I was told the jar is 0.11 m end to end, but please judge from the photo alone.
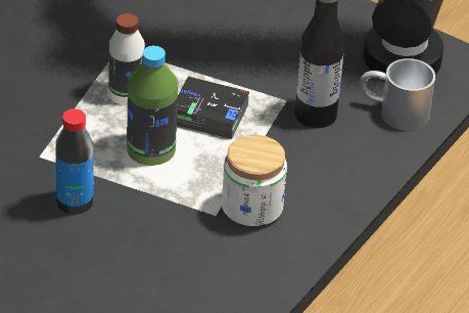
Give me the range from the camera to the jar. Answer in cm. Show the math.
Actual size ≈ 12.0 cm
Edges: (251, 225), (257, 136)
Size in the image = sqrt((257 - 251)^2 + (225 - 136)^2) = 89 px
Focal length ≈ 2080 px
Distance from the camera = focal length * actual size / size in the image = 2080 * 12.0 / 89 = 280.4 cm
